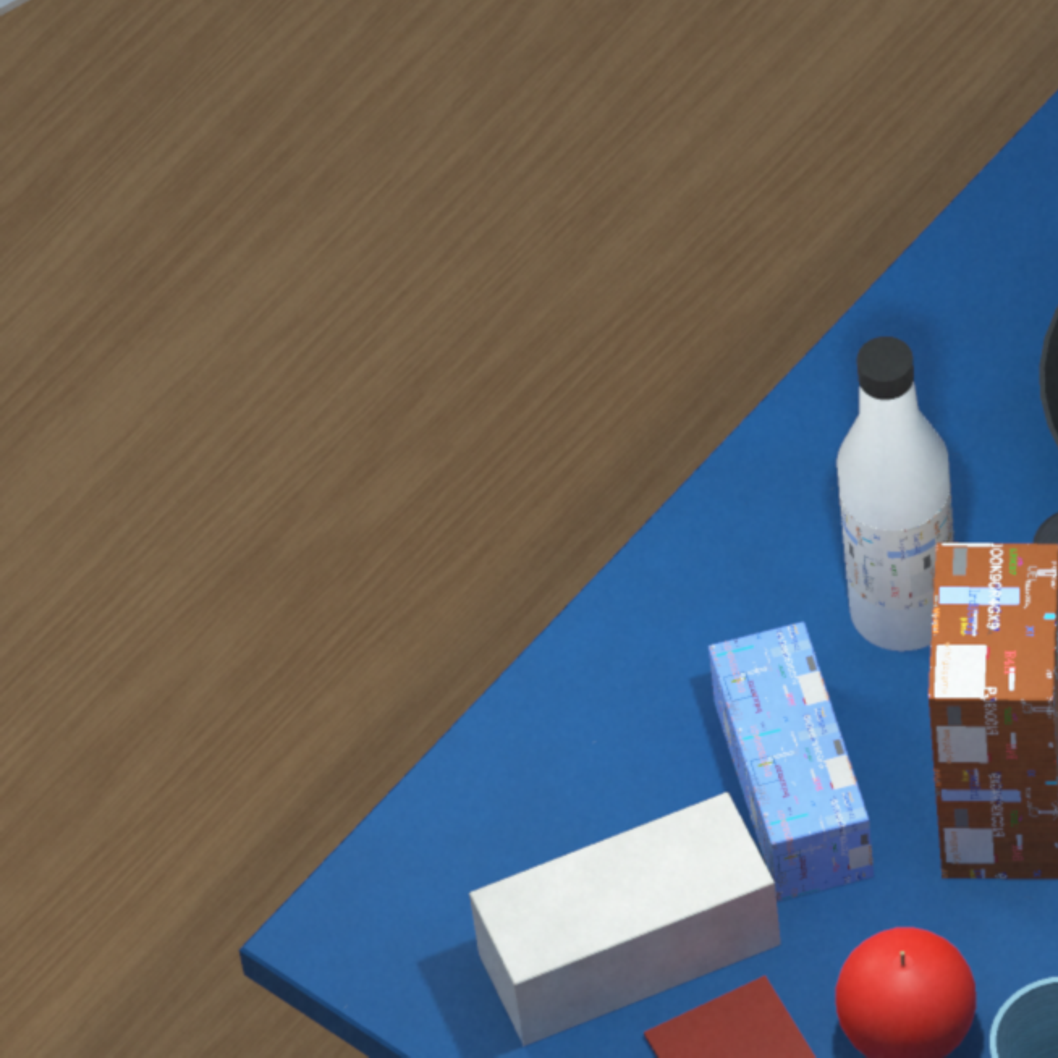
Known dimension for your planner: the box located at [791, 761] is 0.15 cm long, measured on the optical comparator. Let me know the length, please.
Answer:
That 0.15 cm doesn't fit this picture. I'd estimate 0.15 metres.
